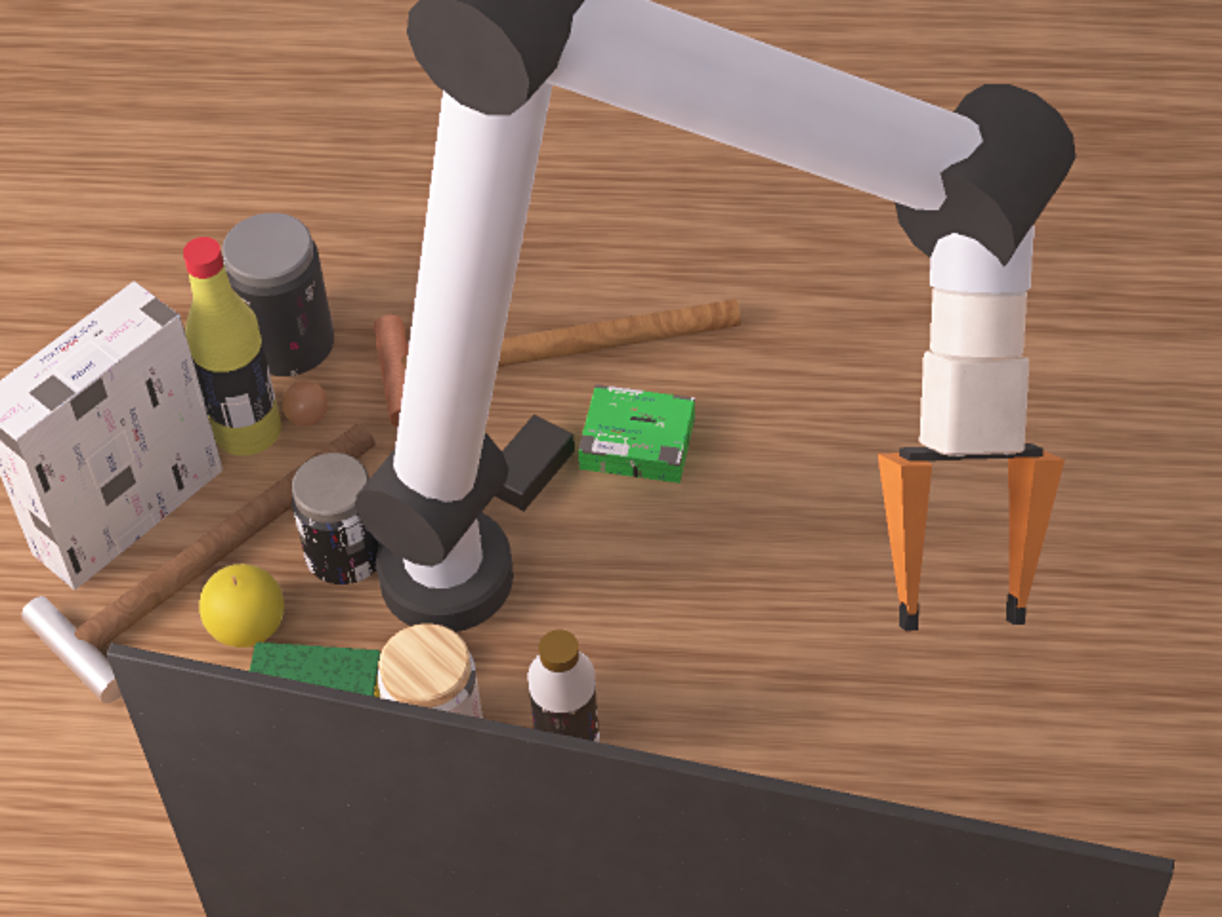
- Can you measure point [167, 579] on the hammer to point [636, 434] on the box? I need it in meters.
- Around 0.41 m, point to point.
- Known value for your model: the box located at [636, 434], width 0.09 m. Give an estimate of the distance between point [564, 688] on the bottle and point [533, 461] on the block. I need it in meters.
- Straight line: 0.29 m.
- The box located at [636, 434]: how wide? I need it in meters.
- That's given as 0.09 m.
